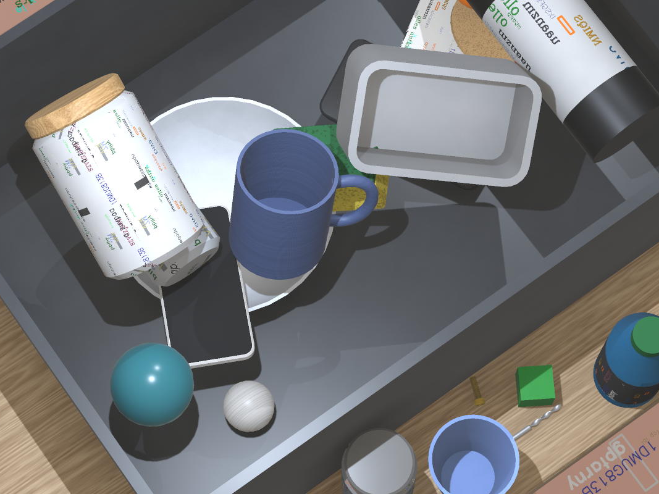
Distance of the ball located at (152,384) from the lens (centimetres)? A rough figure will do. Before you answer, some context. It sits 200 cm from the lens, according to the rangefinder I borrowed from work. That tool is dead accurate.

That's 200 cm.

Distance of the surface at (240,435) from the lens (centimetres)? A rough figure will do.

The depth is 216 cm.

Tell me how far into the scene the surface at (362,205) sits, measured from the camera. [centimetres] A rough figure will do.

205 cm.

